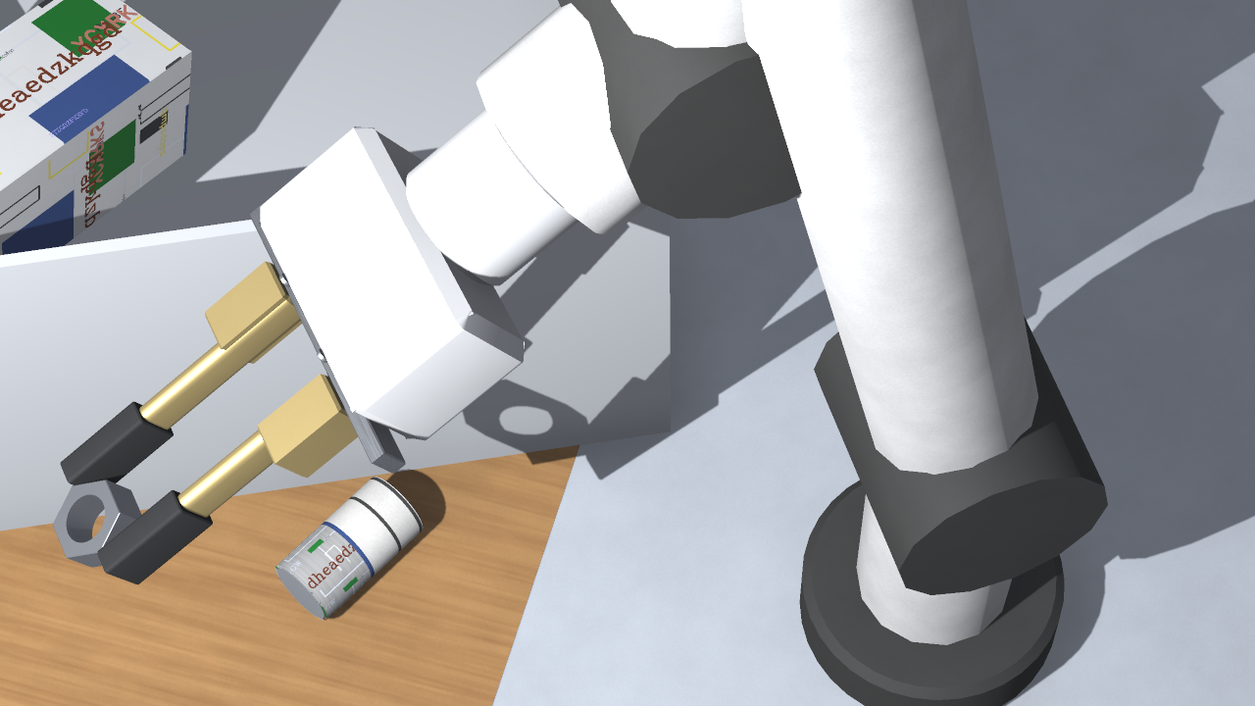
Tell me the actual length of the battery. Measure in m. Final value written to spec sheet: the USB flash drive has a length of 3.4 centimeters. 0.066
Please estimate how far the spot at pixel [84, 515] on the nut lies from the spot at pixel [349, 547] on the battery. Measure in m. 0.296
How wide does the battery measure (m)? 0.032
